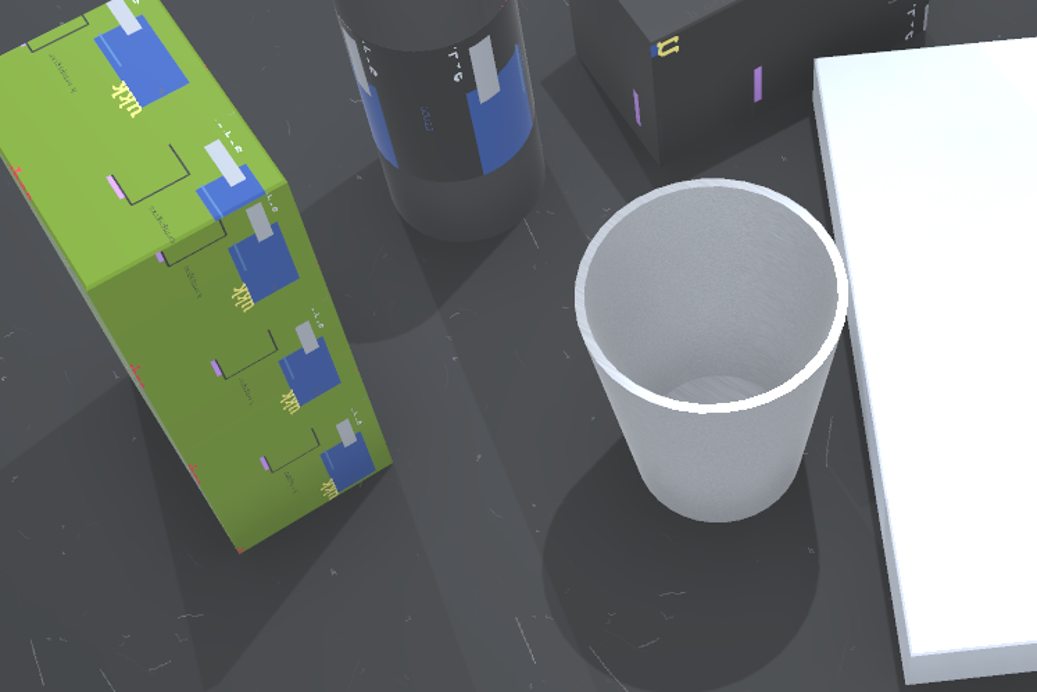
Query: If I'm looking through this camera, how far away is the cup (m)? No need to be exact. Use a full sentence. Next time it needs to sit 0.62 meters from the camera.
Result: Along the camera's viewing axis, the cup is 0.68 meters out.
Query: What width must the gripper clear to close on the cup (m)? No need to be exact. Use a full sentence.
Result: For the cup, the width is 0.08 meters.
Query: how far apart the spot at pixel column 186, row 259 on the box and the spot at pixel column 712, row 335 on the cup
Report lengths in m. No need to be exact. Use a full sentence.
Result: The spot at pixel column 186, row 259 on the box and the spot at pixel column 712, row 335 on the cup are 0.21 meters apart.
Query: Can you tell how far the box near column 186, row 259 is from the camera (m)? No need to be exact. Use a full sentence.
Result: Seen from the camera, the box near column 186, row 259 lies at a depth of 0.54 meters.
